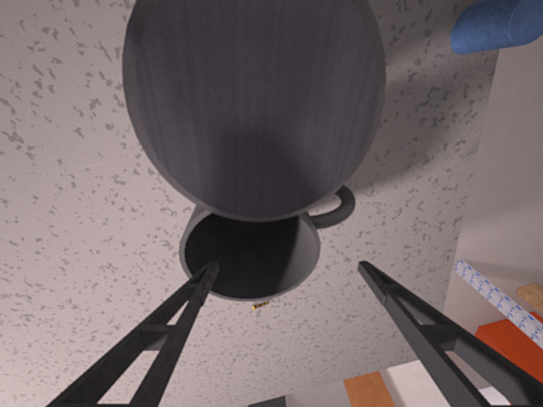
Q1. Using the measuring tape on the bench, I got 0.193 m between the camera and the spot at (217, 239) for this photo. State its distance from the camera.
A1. The depth is 0.193 m.

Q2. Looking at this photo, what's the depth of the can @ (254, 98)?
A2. The camera is 0.04 m from the can @ (254, 98).

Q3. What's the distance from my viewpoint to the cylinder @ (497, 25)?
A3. Depth: 0.13 m.

